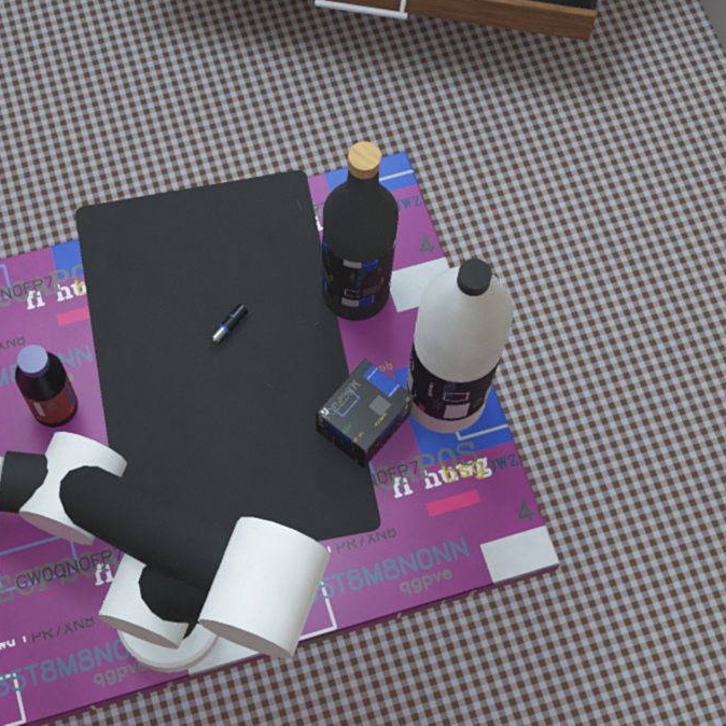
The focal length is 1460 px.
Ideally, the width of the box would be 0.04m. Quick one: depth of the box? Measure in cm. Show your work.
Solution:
True size ≈ 9.1 cm
Opposite edges: (335, 445), (392, 380)
Size in pixels = √((392 - 335)² + (445 - 380)²) = 86 px
Distance from the camera = focal length × true size / size in pixels = 1460 × 9.1 / 86 = 154.5 cm
